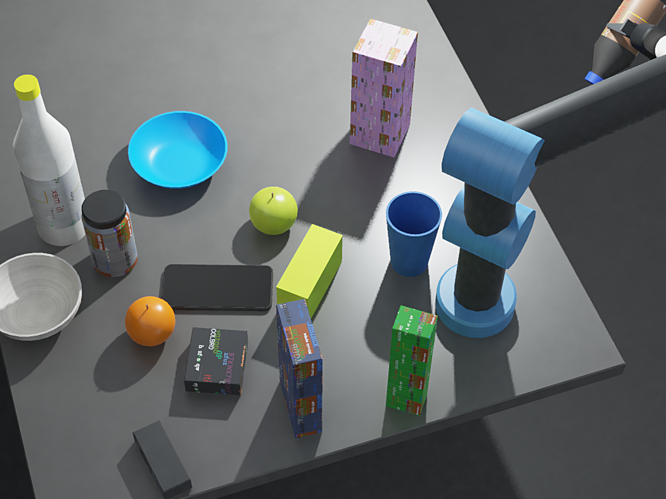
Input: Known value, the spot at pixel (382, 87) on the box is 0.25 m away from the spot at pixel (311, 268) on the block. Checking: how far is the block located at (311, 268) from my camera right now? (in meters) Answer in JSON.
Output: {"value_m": 1.55}
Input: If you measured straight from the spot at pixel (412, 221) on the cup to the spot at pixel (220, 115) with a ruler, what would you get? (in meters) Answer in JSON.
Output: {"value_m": 0.33}
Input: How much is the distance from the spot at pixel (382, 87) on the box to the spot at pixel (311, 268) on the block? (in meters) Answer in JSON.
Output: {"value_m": 0.25}
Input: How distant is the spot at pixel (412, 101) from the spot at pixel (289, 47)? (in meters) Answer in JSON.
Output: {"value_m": 0.2}
